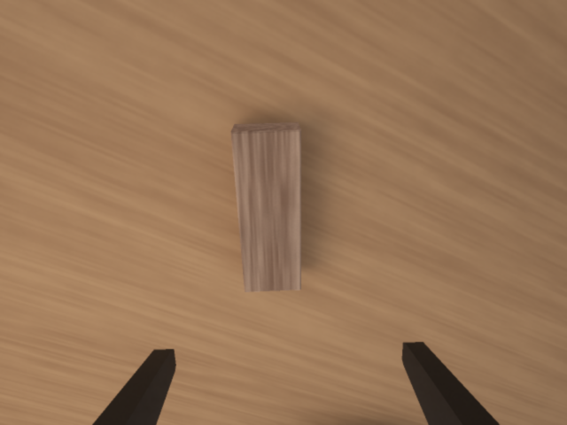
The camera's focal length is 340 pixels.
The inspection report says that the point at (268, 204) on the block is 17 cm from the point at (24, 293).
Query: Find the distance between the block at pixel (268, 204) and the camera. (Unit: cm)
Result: roughly 17.3 cm
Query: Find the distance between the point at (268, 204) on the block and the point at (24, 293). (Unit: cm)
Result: 17 cm
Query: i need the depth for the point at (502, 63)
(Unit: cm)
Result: roughly 16.8 cm
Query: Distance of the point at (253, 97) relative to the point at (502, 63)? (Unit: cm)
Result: roughly 12.4 cm
